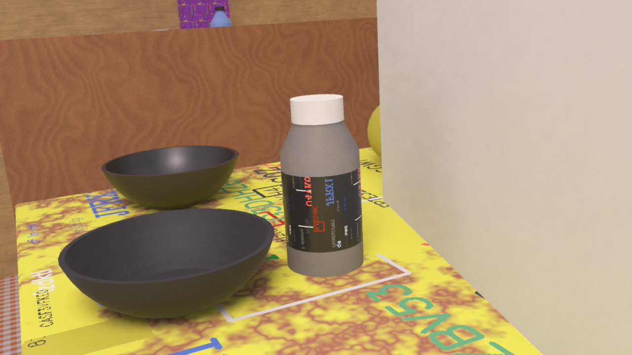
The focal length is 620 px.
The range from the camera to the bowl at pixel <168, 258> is 371 millimetres.
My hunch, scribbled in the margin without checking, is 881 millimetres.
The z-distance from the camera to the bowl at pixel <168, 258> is 371 millimetres.
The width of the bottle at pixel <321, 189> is 45 millimetres.
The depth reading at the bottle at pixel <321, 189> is 340 millimetres.
